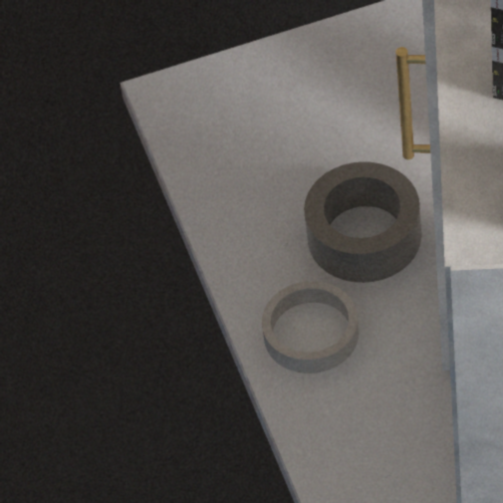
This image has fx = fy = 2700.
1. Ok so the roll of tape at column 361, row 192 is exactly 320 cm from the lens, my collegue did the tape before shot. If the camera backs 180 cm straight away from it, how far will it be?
500 cm
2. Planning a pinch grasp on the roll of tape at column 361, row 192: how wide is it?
13 cm
